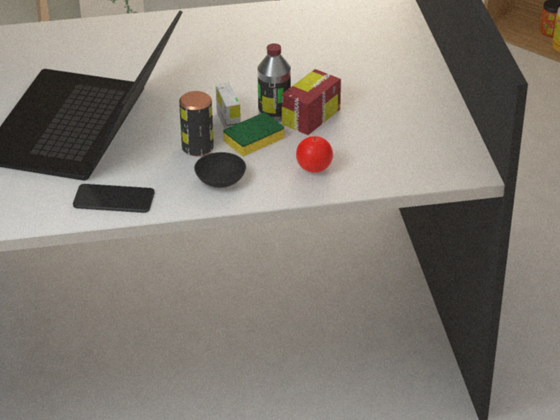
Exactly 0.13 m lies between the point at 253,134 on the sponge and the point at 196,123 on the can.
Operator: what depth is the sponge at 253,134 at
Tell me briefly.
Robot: 2.94 m from the camera.
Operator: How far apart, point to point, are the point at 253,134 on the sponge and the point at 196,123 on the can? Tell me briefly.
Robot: It comes to 0.13 m.
